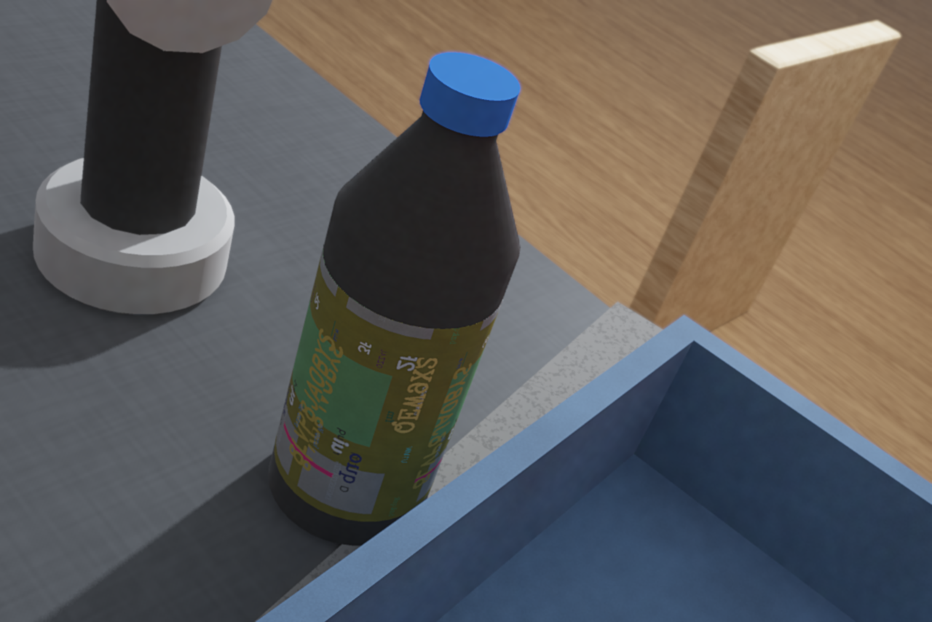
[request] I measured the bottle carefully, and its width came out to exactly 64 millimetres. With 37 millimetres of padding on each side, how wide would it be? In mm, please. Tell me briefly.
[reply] That would be 138 millimetres.
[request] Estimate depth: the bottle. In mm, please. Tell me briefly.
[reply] 367 millimetres from the camera.
